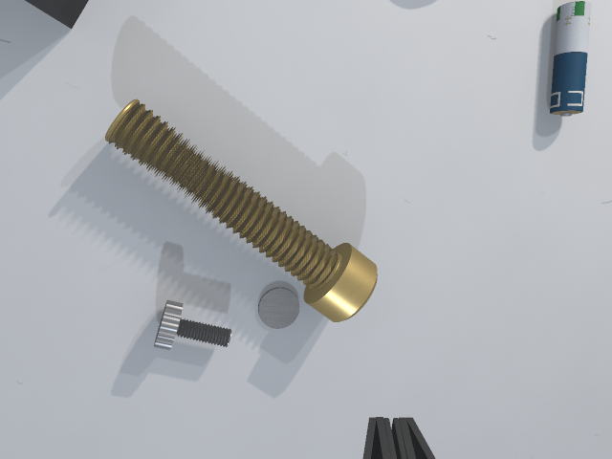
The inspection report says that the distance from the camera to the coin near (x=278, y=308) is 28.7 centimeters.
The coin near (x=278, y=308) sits 28.7 centimeters from the camera.
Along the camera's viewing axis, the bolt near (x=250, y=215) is 24.7 centimeters out.
